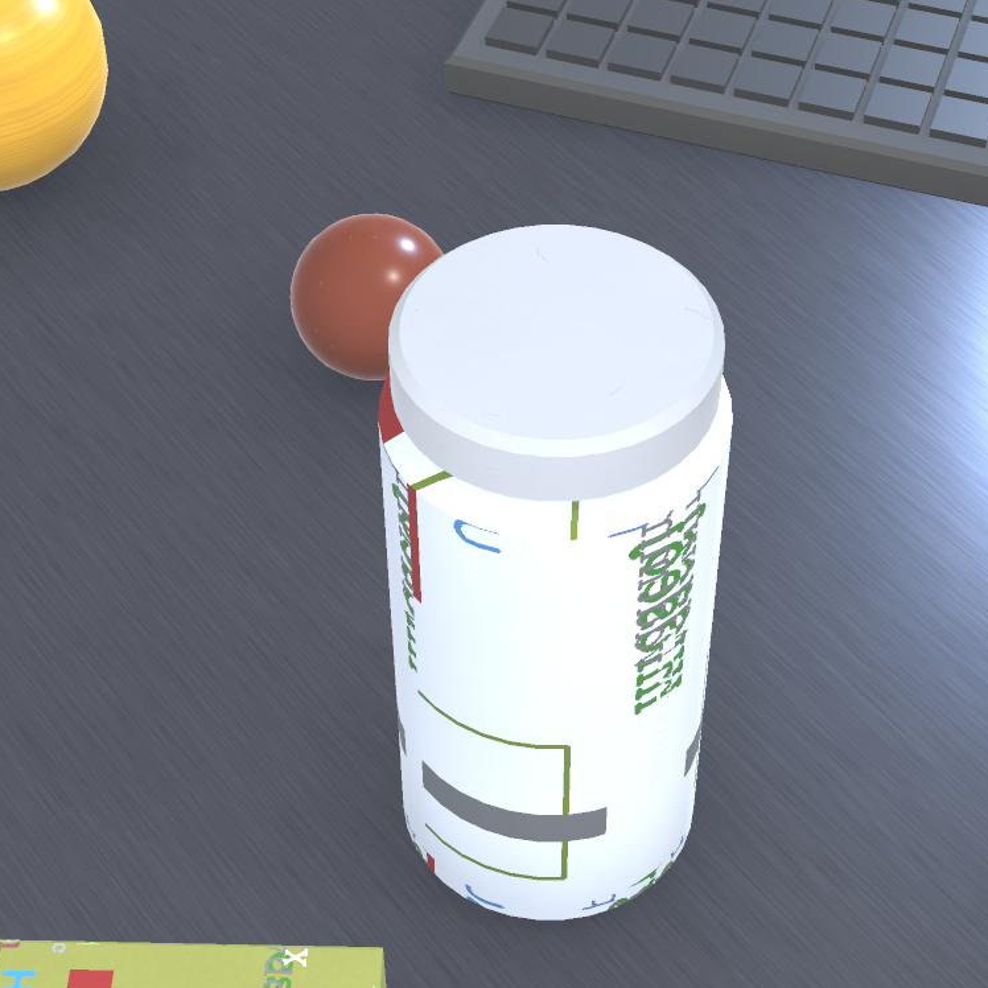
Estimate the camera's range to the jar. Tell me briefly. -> About 39.4 centimetres.
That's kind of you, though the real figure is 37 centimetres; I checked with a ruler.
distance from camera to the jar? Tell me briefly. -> That's 37 centimetres.
